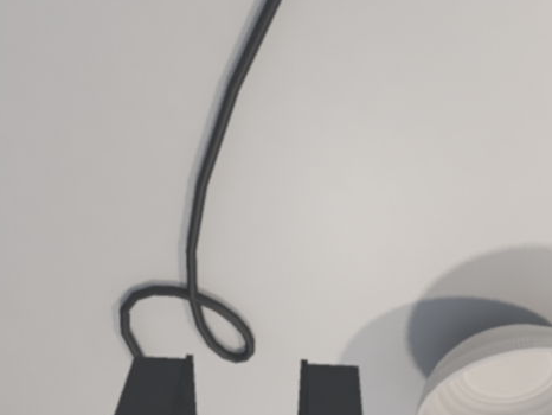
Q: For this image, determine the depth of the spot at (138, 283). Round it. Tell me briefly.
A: Estimated at 35 centimetres.
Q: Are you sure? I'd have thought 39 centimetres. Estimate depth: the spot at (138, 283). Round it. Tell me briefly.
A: 35 centimetres.
